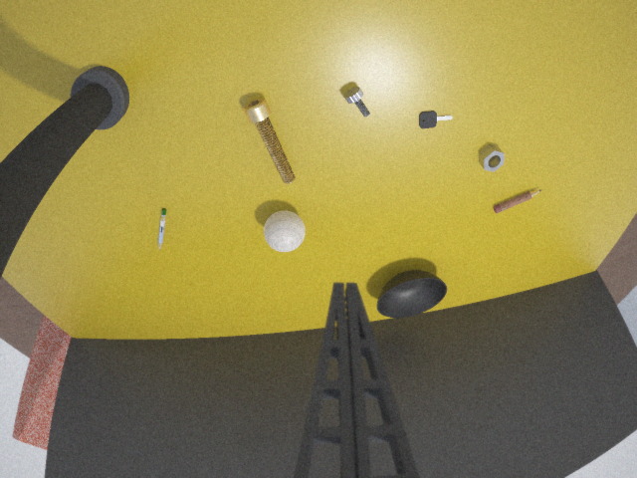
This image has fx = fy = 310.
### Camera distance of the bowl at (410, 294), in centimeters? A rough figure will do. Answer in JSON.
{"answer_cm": 72}

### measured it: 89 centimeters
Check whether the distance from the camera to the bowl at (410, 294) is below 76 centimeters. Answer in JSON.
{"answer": false}

